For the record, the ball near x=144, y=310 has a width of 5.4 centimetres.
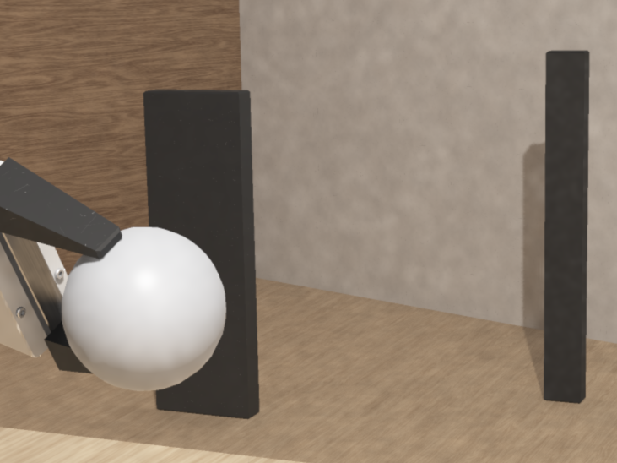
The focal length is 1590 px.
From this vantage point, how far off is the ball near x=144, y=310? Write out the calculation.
Real size ≈ 5.4 cm (as stated)
Endpoints: (75, 354), (213, 267)
Size in the image = √((213 − 75)² + (354 − 267)²) = 163 px
Depth = focal length × real size / size in the image = 1590 × 5.4 / 163 = 52.7 cm
